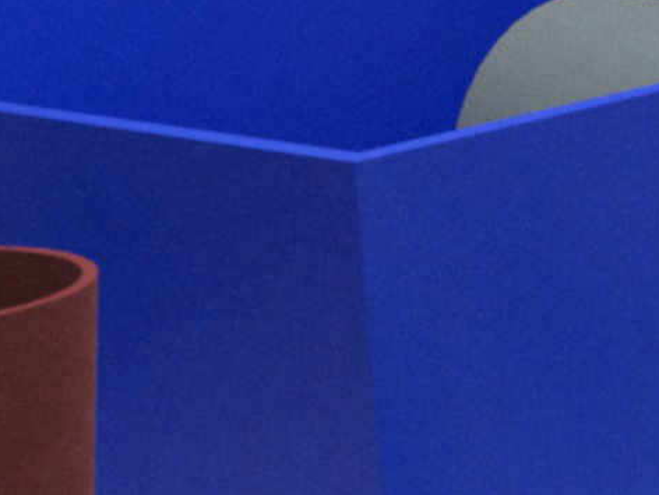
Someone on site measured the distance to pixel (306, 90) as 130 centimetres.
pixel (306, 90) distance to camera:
130 centimetres.
